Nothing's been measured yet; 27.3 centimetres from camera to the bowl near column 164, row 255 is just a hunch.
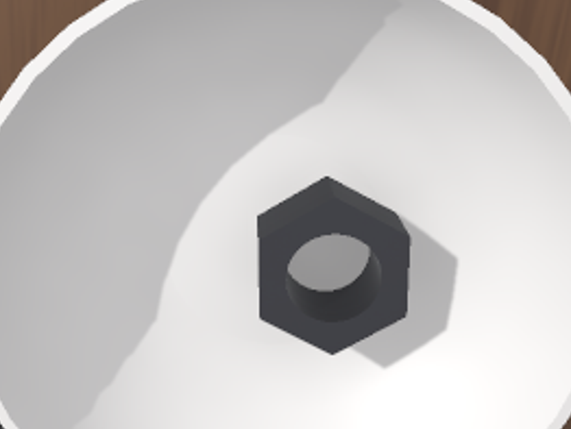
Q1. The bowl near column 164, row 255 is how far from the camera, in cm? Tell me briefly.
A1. It's roughly 21.7 centimetres from the lens.

